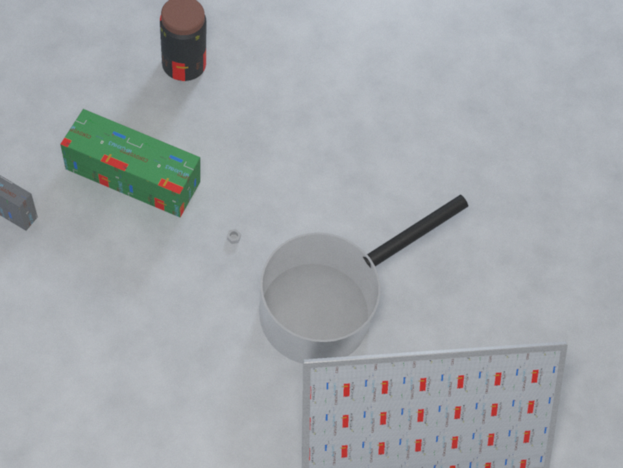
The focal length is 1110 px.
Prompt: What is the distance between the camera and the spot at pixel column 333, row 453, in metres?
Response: Relative to the camera, the spot at pixel column 333, row 453 sits at a depth of 1.48 meters.

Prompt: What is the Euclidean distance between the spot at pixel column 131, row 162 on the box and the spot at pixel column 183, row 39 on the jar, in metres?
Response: Measured point to point, the spot at pixel column 131, row 162 on the box and the spot at pixel column 183, row 39 on the jar are 0.22 meters apart.

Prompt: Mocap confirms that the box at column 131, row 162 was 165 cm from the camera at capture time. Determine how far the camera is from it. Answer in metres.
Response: The z-distance from the camera to the box at column 131, row 162 is 1.65 meters.

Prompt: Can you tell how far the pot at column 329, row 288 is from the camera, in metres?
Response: Seen from the camera, the pot at column 329, row 288 lies at a depth of 1.66 meters.

